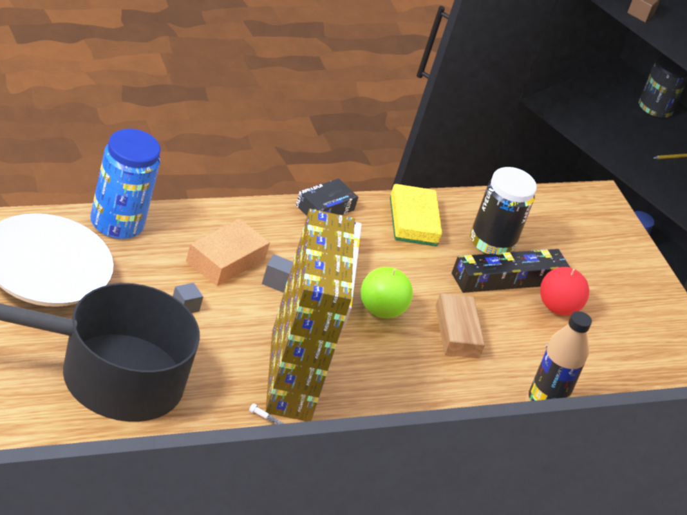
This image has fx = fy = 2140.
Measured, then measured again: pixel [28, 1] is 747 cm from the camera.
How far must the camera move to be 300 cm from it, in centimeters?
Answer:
447 cm
